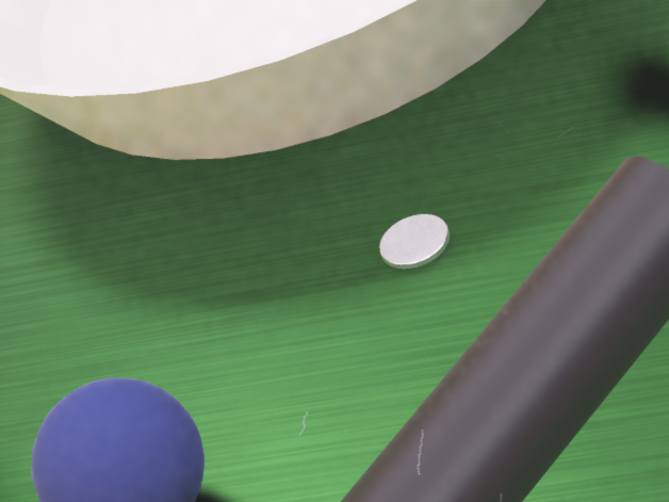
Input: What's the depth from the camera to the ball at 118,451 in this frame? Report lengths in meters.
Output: 0.428 m.
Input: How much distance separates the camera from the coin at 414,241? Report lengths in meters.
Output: I'd say 0.502 m.
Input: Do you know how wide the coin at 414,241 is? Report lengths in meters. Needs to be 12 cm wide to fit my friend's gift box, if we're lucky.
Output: 0.018 m, roughly.
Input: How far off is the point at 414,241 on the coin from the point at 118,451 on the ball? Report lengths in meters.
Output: Roughly 0.109 m.
